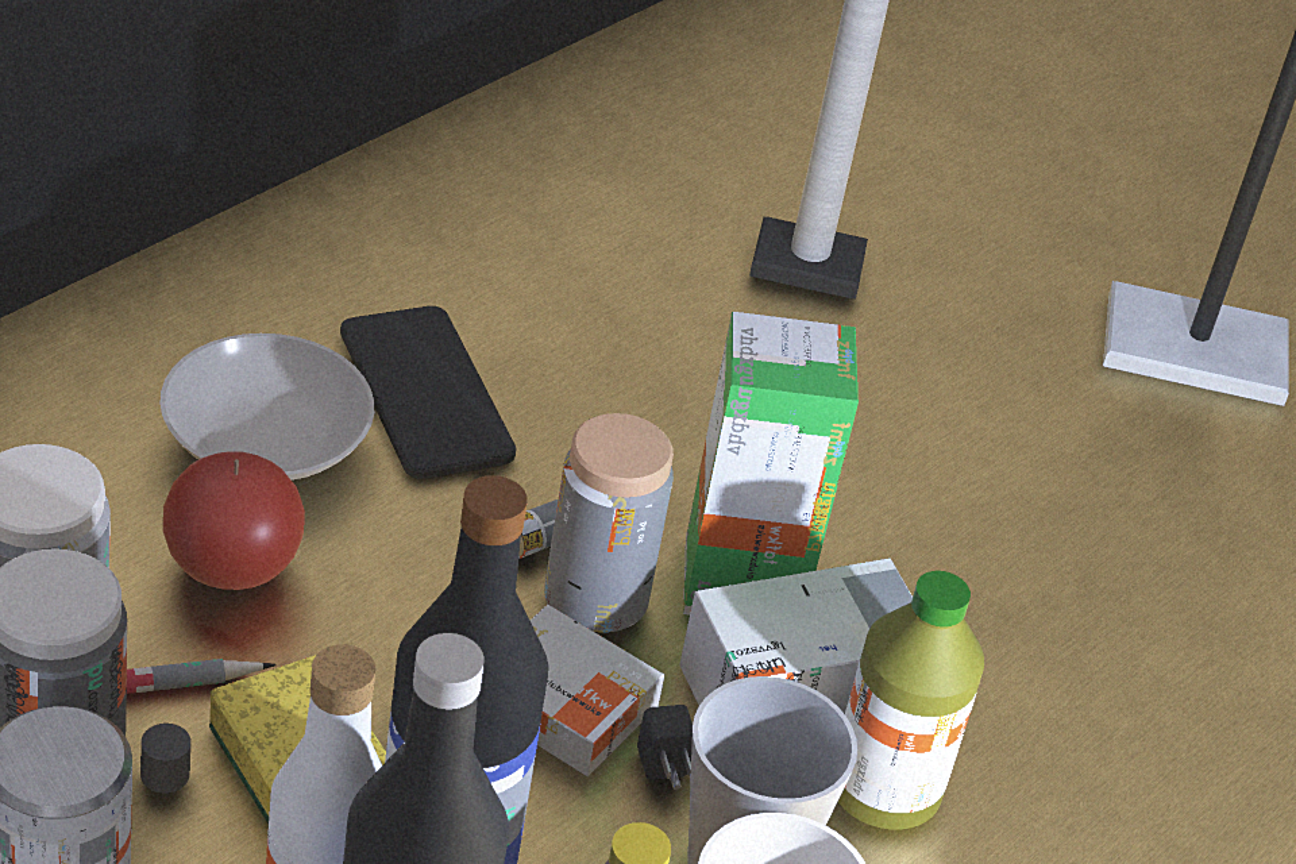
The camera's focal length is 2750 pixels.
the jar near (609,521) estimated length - 0.13 m
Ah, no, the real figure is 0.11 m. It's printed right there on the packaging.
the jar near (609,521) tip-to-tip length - 0.11 m
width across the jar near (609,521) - 0.05 m
